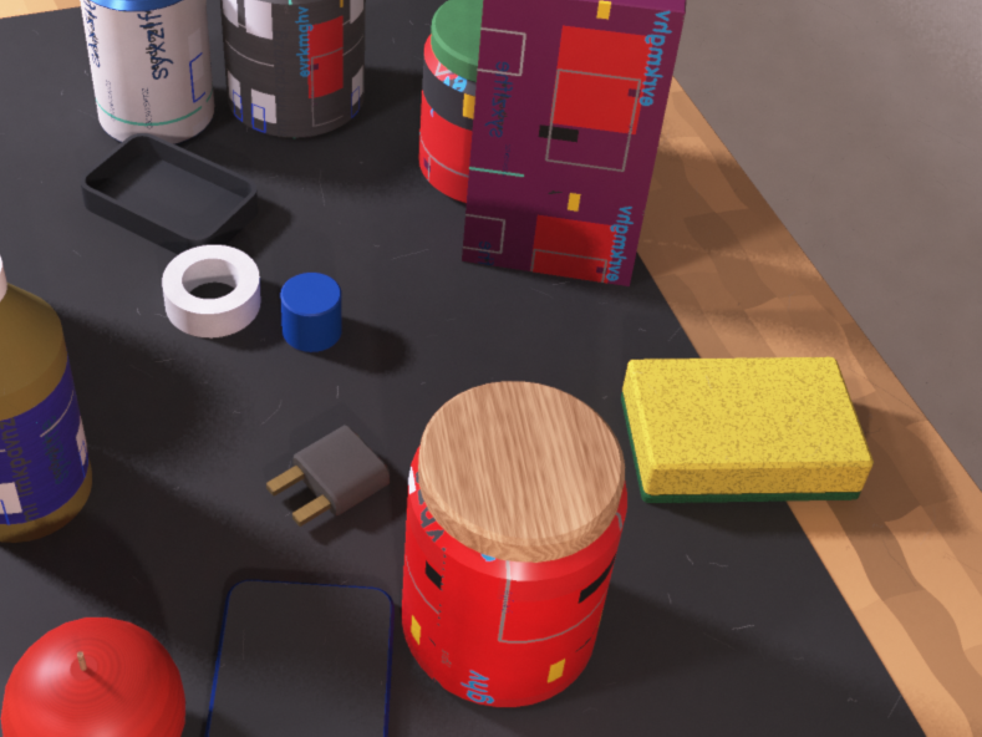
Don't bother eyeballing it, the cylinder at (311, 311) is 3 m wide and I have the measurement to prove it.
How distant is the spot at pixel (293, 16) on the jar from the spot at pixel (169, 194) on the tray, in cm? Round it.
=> About 13 centimetres, straight-line.
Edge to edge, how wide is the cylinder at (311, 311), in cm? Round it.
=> That 3 m doesn't fit this picture. I'd estimate 3 centimetres.
